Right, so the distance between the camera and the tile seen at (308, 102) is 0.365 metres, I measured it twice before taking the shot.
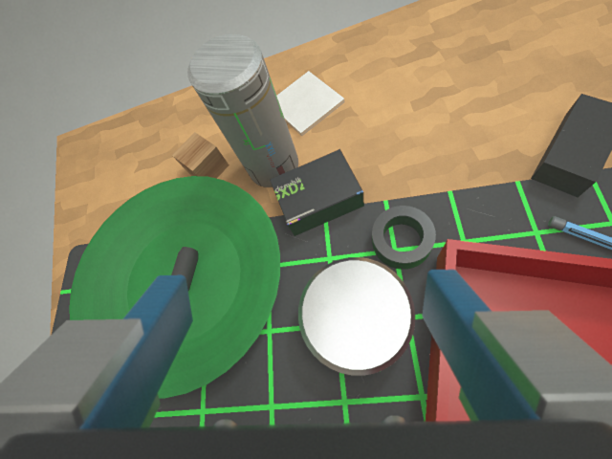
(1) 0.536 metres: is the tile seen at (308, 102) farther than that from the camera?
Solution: Nope.
